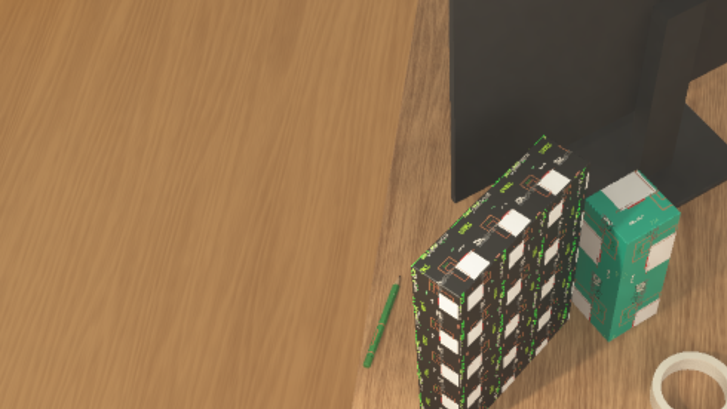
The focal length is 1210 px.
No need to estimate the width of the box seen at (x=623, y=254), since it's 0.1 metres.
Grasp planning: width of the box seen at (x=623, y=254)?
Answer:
0.1 metres, as you mentioned.
